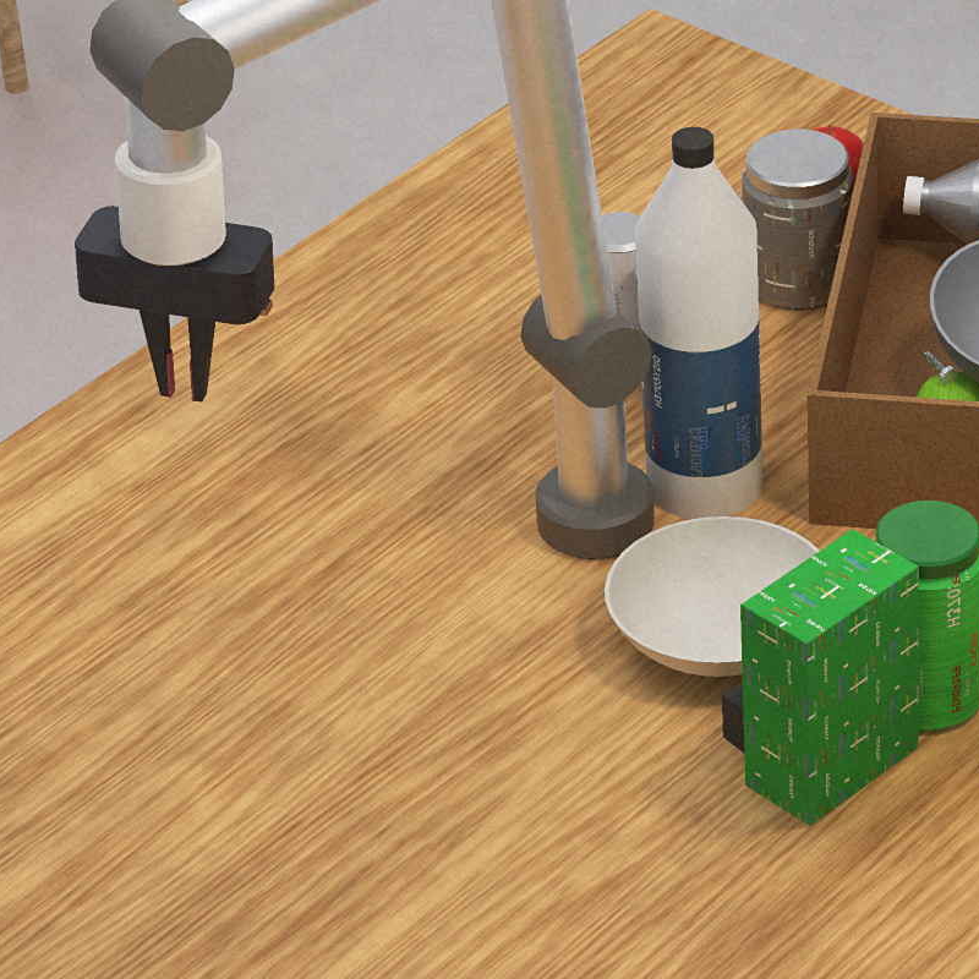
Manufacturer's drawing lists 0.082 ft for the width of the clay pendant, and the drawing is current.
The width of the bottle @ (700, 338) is 0.3 ft.
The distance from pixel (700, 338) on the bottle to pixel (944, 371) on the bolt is 0.7 ft.
